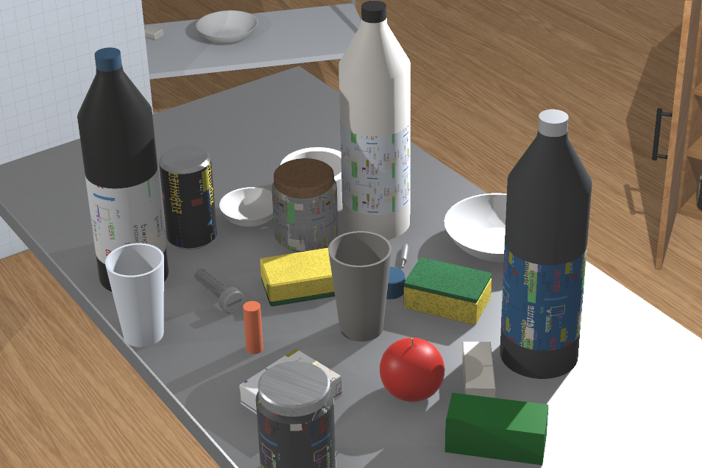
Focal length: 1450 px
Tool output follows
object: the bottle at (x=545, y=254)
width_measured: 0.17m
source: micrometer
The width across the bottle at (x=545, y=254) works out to 0.17m.
